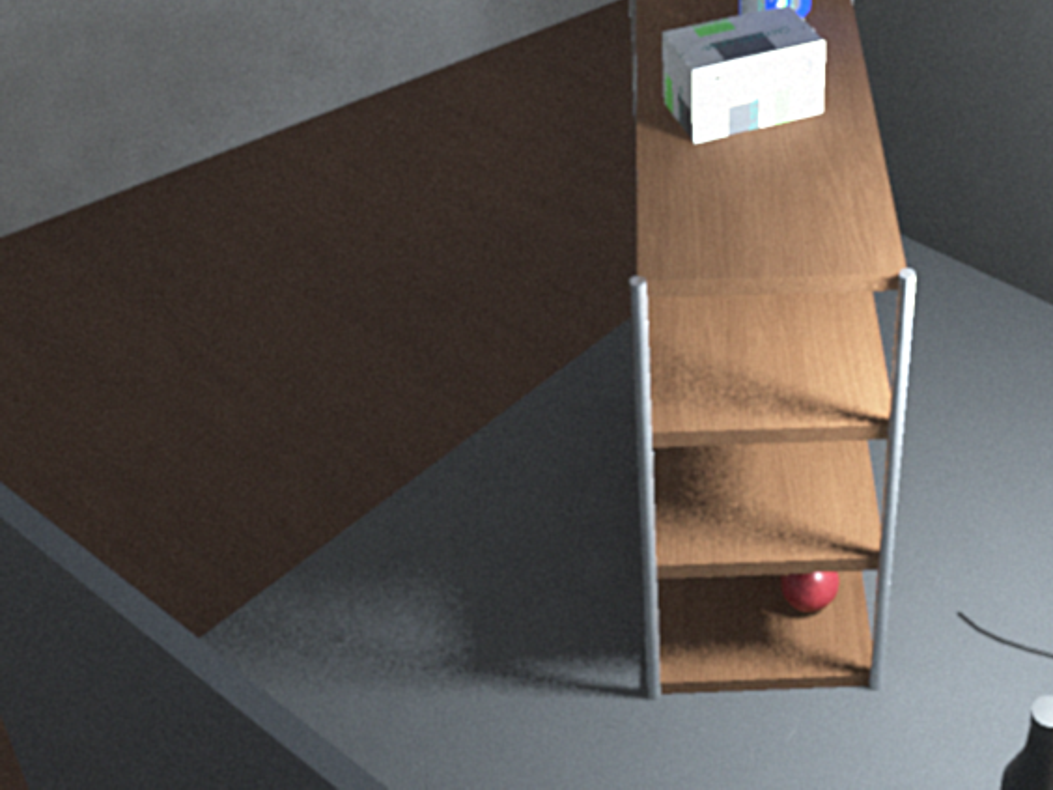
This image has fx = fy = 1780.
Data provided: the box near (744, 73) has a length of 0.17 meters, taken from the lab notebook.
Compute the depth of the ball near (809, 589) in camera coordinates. The depth is 2.11 meters.
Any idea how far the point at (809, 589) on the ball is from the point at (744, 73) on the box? Straight line: 0.64 meters.
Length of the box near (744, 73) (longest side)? It's 0.17 meters, as stated.
